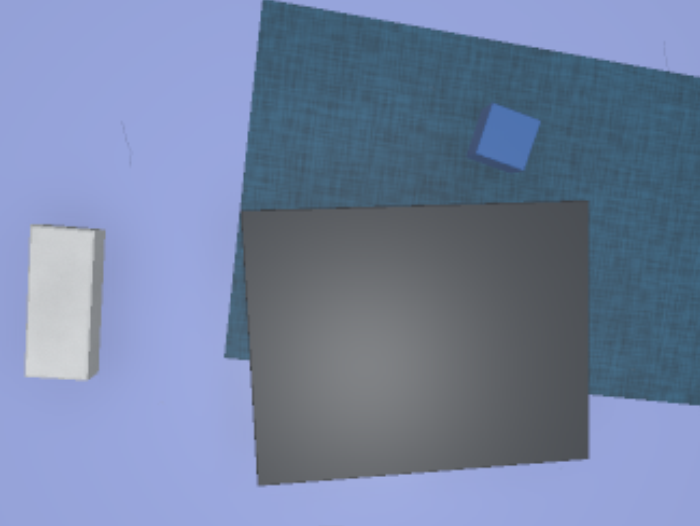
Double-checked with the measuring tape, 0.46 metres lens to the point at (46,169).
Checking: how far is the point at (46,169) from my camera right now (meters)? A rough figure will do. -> 0.46
